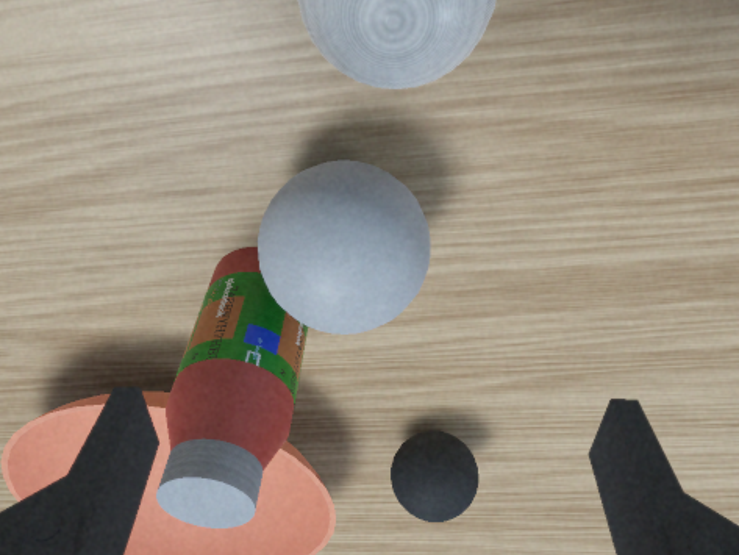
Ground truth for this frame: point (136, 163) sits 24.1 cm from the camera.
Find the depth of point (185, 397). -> The camera is 21.3 cm from point (185, 397).
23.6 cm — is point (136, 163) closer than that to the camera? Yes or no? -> no
